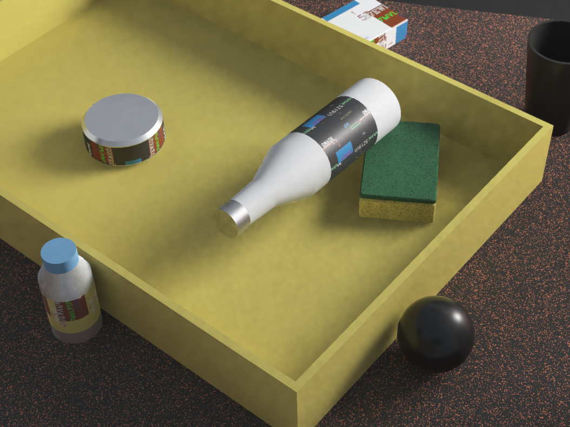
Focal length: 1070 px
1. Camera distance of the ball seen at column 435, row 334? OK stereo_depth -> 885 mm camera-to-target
Relative to the camera, the ball seen at column 435, row 334 sits at a depth of 885 mm.
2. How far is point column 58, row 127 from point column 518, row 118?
The 3D distance between point column 58, row 127 and point column 518, row 118 comes to 489 mm.
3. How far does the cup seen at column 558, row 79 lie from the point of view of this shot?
Measured from the camera, the cup seen at column 558, row 79 is 1075 mm away.
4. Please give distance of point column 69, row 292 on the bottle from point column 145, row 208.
From point column 69, row 292 on the bottle to point column 145, row 208 it is 182 mm.
